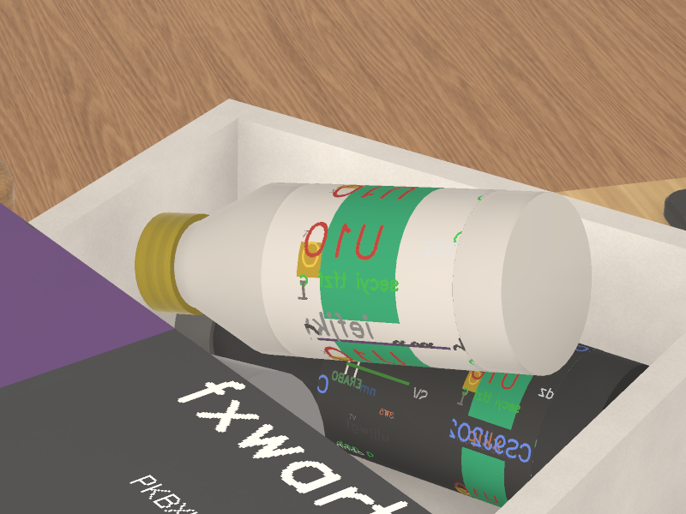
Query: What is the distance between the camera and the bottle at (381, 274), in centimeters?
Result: 72.7
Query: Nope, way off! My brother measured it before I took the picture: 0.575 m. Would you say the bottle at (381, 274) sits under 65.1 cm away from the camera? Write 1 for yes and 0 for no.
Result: 1
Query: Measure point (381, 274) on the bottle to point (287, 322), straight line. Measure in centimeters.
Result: 2.9
